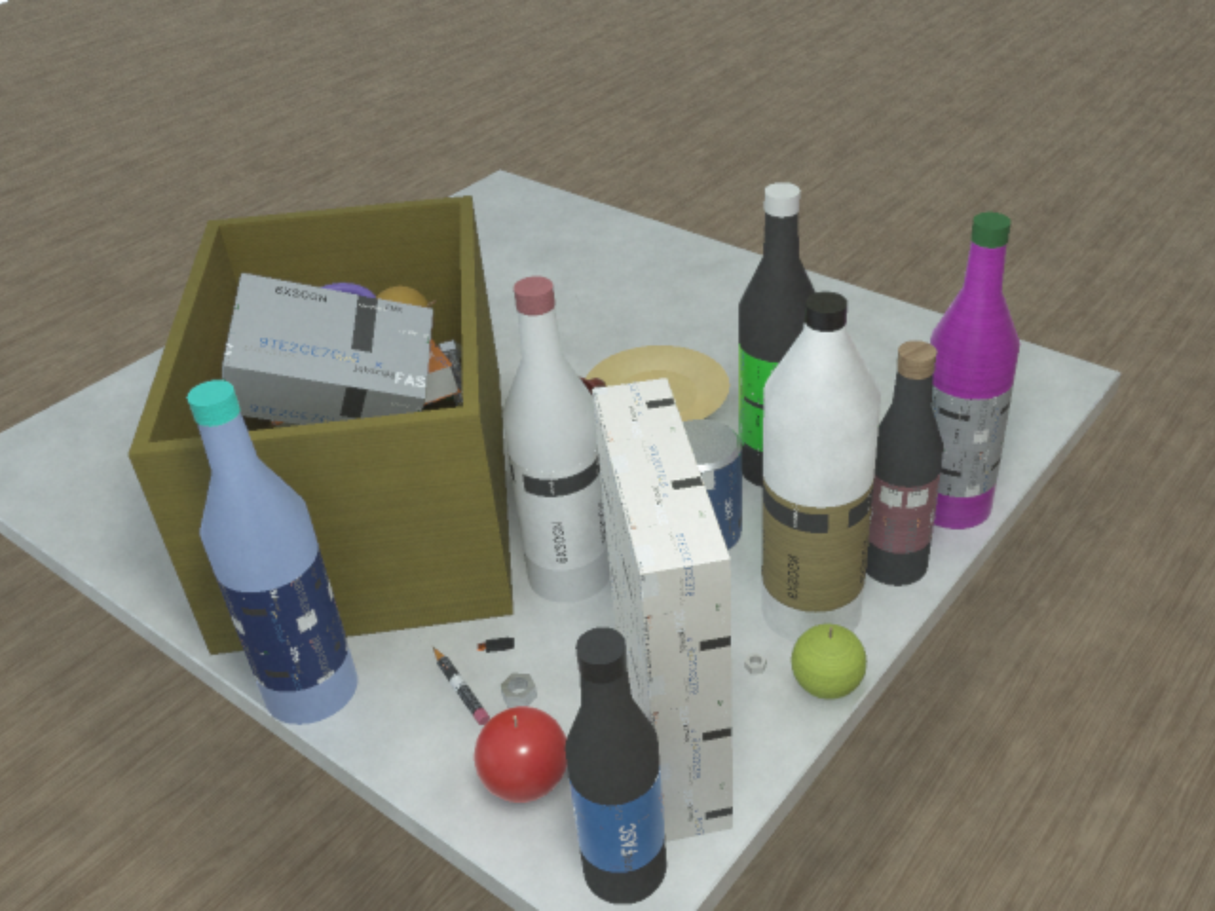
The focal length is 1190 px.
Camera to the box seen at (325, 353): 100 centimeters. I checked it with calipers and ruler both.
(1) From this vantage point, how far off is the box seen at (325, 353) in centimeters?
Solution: 100 centimeters
